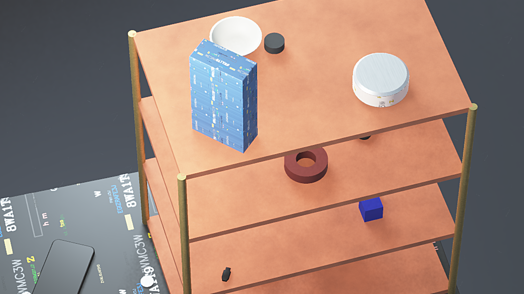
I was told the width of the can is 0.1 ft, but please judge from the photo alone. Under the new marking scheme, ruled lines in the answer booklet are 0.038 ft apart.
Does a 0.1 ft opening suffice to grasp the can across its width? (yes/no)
no
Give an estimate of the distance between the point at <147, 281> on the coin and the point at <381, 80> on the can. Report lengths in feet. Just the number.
2.2
